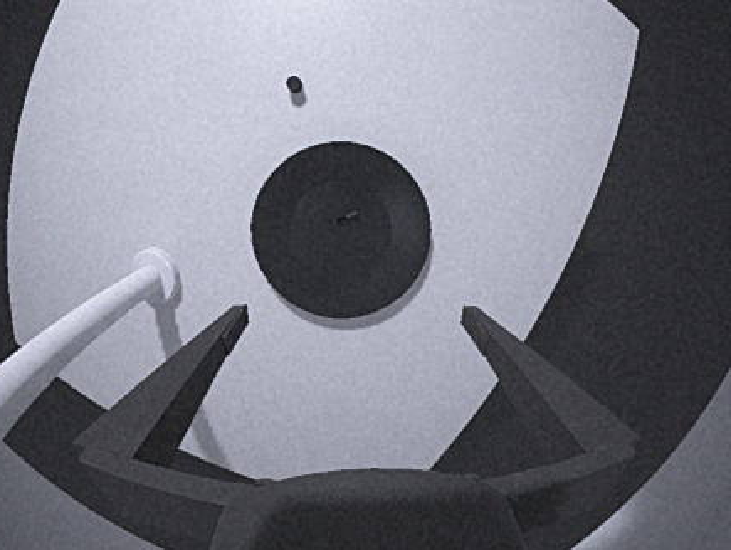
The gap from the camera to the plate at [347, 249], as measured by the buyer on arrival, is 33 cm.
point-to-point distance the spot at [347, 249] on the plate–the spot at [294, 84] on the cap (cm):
17
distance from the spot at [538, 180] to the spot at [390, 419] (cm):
35
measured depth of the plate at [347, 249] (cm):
33
